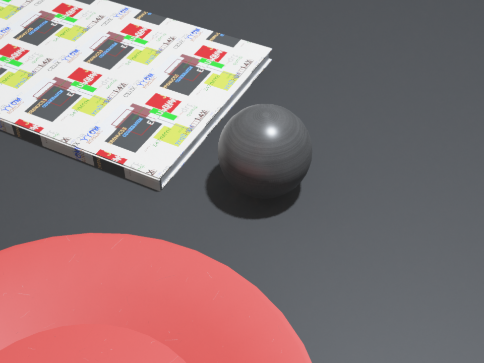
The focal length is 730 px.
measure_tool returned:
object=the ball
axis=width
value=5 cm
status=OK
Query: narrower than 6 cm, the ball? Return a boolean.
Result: true
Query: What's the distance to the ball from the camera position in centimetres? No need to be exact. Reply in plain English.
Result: 38 cm.
